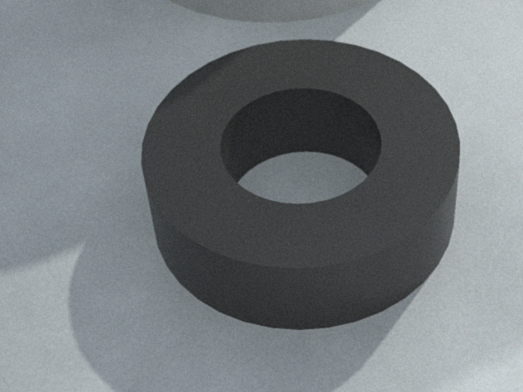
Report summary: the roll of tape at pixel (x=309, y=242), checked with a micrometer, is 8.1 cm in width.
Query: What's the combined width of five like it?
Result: 40.5 cm
